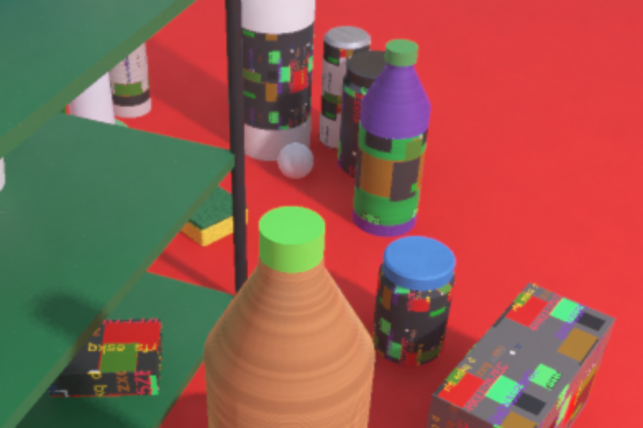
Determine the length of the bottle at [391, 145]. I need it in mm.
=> Around 197 mm, longest side.
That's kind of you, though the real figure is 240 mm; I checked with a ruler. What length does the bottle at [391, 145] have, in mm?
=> 240 mm.
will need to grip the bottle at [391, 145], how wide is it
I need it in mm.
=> 78 mm wide.
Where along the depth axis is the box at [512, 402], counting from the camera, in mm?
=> That's 744 mm.
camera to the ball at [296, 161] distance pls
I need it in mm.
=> 1190 mm from the camera.
